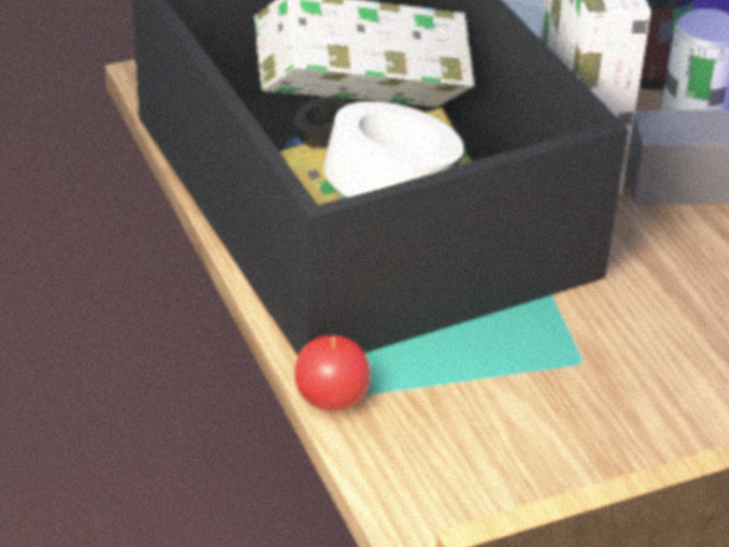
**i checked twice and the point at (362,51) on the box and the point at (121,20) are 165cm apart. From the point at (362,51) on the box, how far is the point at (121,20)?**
165cm

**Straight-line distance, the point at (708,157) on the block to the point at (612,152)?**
About 16cm

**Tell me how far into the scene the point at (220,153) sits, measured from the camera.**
About 142cm

